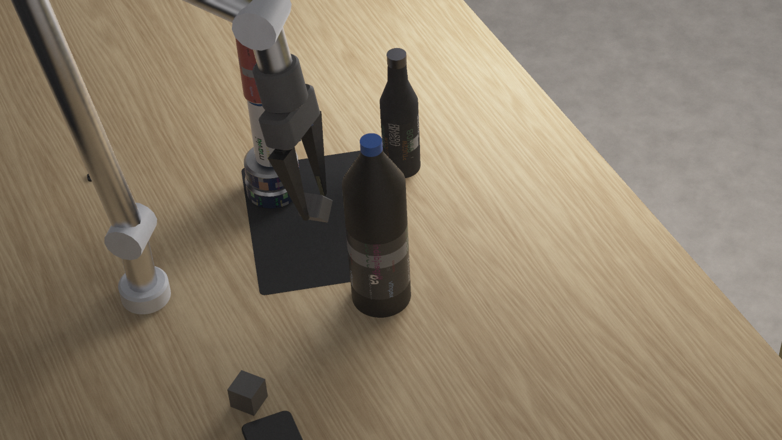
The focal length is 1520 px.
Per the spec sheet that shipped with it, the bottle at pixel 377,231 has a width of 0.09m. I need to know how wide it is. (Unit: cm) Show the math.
Physical span = 9.0 cm (from the question)
No estimate is needed, so the answer is 9.0 cm.
